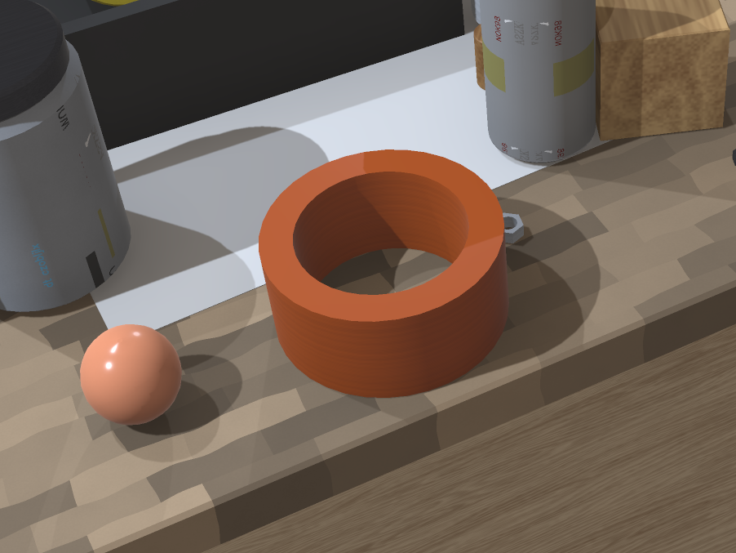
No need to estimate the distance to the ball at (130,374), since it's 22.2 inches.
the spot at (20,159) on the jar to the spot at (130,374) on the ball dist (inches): 3.7
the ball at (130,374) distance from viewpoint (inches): 22.2
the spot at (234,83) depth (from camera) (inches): 28.1
